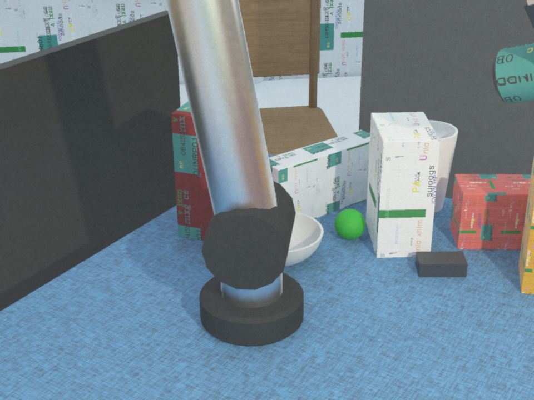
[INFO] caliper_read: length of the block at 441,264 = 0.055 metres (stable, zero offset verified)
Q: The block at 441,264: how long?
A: 0.055 metres
